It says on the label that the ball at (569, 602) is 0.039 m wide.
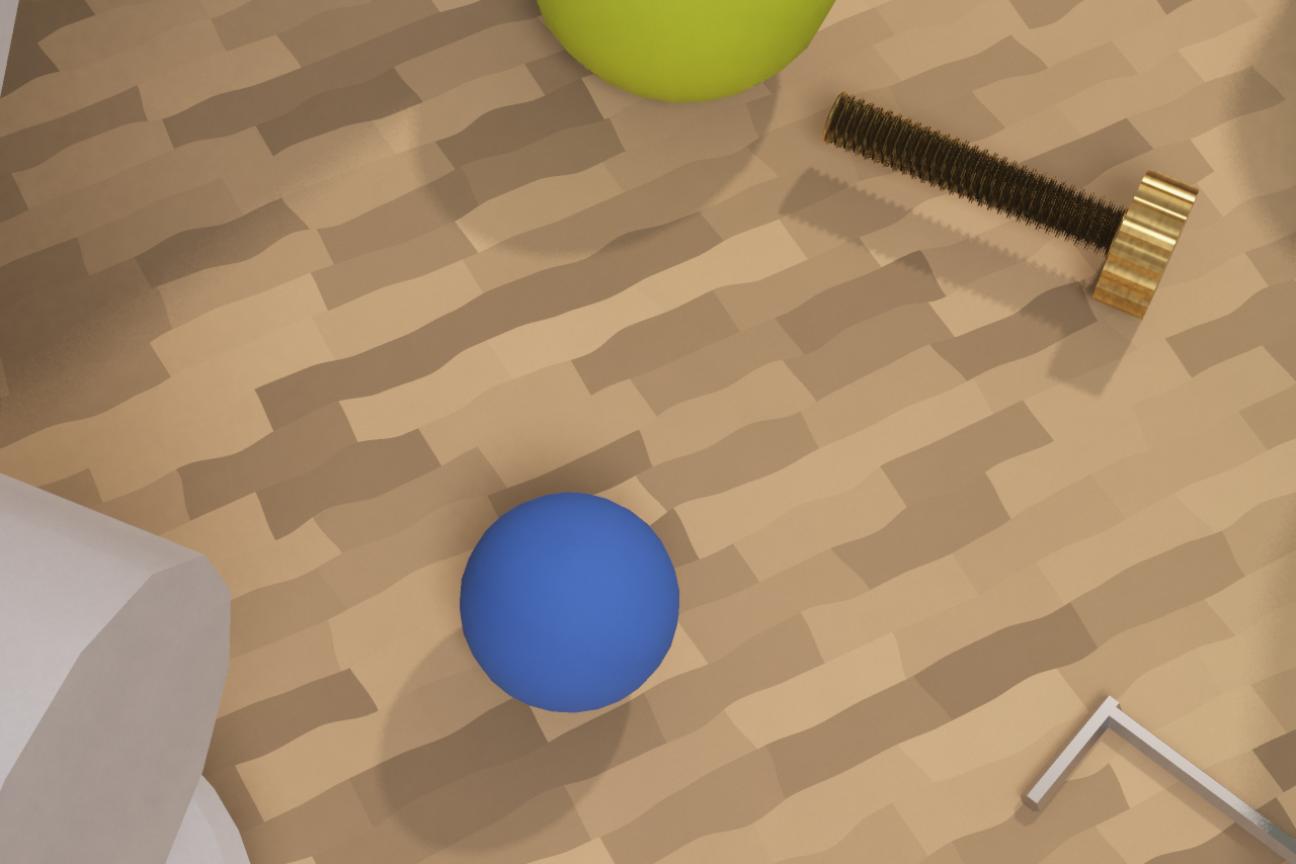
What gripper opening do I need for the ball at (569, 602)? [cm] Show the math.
Physical size = 3.9 cm (your figure)
No estimate is needed, so the answer is 3.9 cm.
